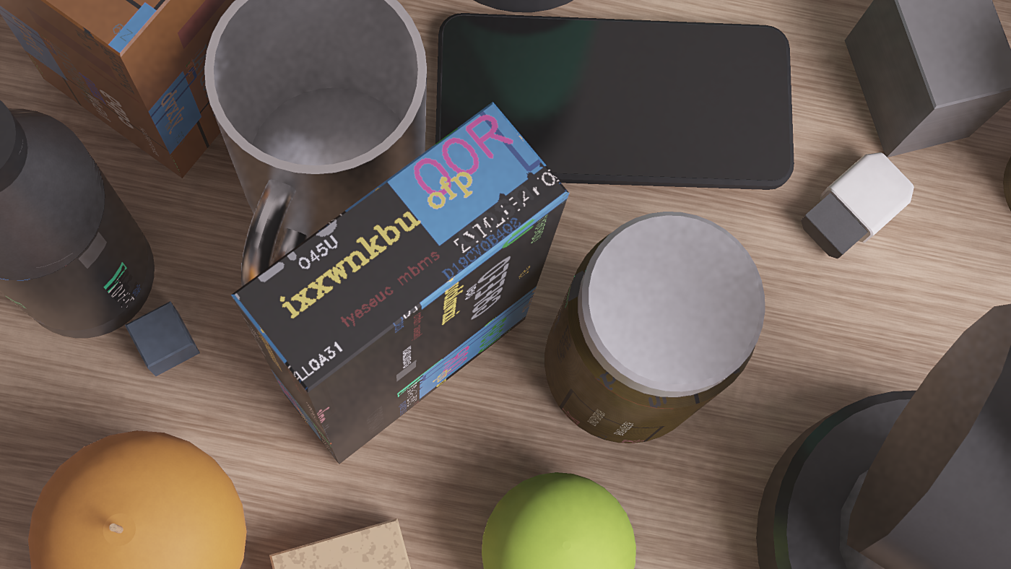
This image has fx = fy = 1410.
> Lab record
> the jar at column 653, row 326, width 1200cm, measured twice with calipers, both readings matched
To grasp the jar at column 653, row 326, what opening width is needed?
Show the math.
1200cm can't be right, so I'll go by the picture.
Distance ≈ 46.5 cm
Edge pixels: (590, 251), (710, 400)
Size in pixels = √((710 − 590)² + (400 − 251)²) = 191 px
Actual size = distance × size in pixels / focal length = 46.5 × 191 / 1410 = 6.3 cm
